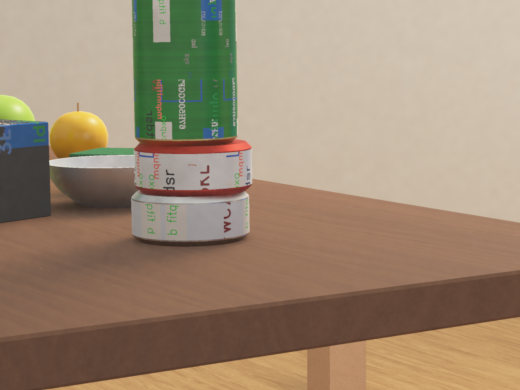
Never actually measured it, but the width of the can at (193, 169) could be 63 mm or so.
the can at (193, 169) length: 83 mm
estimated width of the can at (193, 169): 35 mm
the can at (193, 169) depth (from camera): 976 mm
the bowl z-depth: 1168 mm
